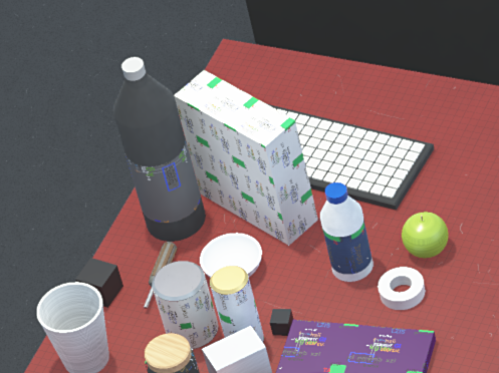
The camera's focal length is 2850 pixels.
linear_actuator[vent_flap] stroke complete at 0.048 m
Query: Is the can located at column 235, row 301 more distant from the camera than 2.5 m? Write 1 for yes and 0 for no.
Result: 1
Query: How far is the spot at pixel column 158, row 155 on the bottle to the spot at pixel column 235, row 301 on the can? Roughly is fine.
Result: 0.3 m
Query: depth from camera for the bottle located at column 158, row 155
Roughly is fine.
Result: 4 m
